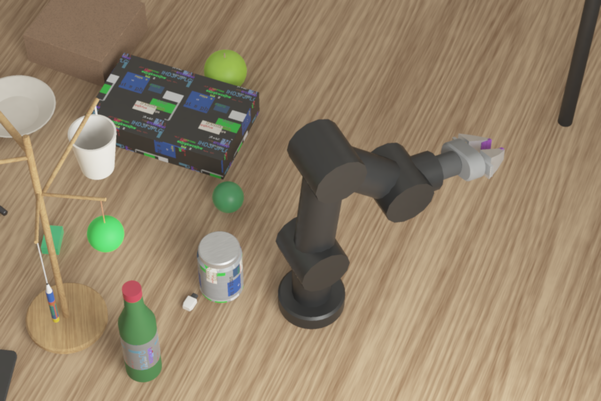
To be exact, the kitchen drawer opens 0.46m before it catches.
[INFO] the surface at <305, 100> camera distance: 2.71m
